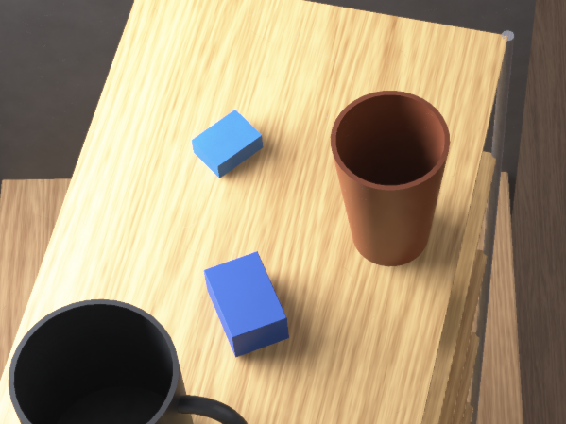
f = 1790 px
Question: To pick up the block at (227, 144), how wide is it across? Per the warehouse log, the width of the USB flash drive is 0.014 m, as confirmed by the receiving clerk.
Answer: 0.038 m

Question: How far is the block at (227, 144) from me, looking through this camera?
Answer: 1.114 m

